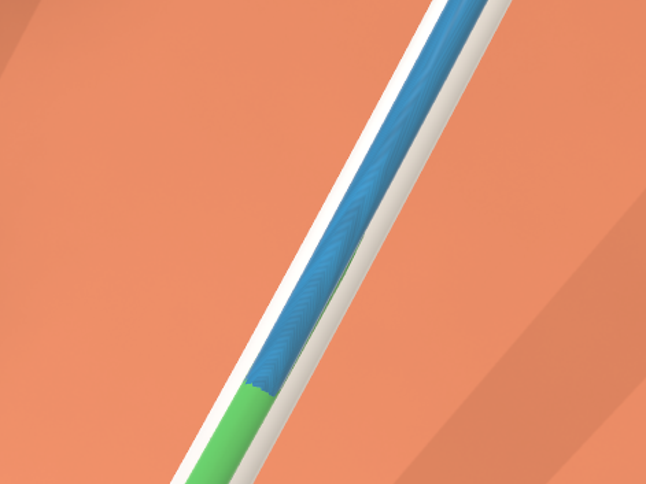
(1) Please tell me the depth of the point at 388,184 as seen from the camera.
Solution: Around 0.915 metres.
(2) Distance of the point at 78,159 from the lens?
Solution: Around 1.166 metres.
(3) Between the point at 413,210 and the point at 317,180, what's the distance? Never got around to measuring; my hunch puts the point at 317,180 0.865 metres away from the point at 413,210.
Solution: Around 0.023 metres.
